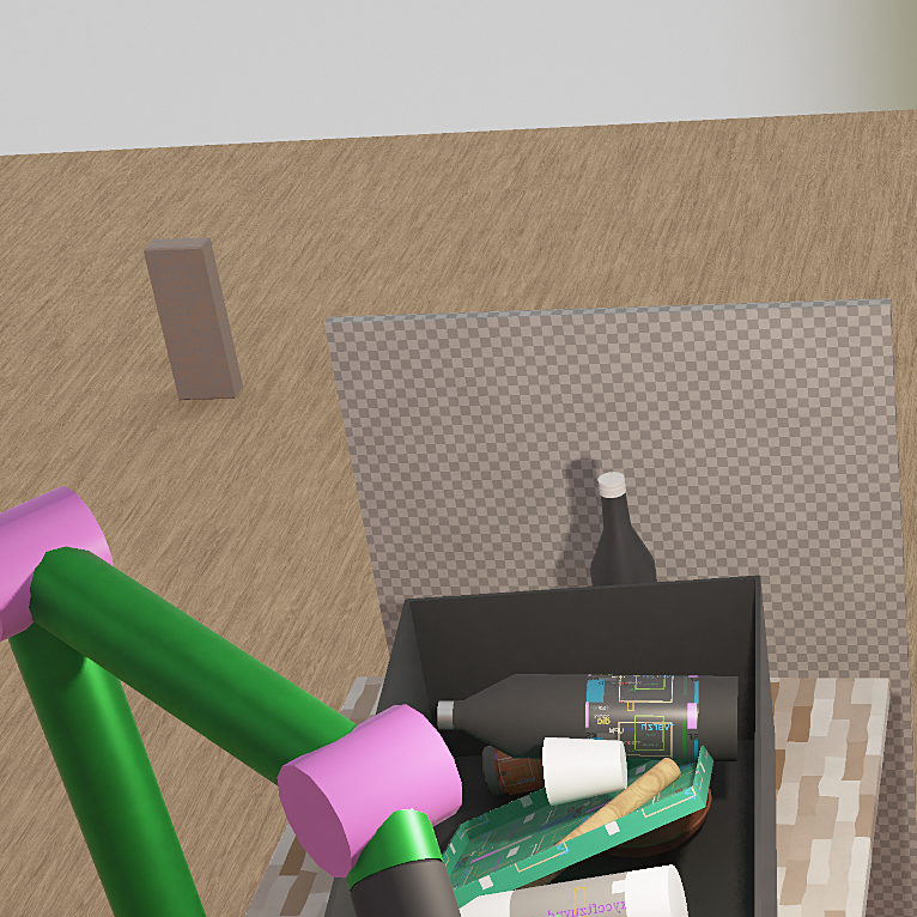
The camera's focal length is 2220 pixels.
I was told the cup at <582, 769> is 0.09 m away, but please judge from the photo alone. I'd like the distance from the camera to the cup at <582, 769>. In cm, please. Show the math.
Physical span ≈ 8.2 cm
Edges: (544, 771), (626, 771)
Span in the image = 626 − 544 = 82 px
Depth = focal length × physical span / span in the image = 2220 × 8.2 / 82 = 222.0 cm
